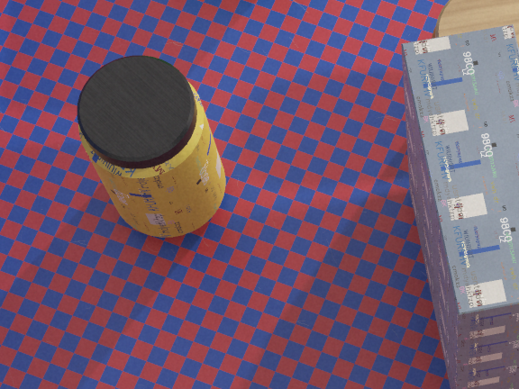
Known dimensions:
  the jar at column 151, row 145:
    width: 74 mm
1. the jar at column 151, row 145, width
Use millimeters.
74 mm.
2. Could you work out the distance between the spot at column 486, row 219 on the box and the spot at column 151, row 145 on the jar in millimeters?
234 mm.
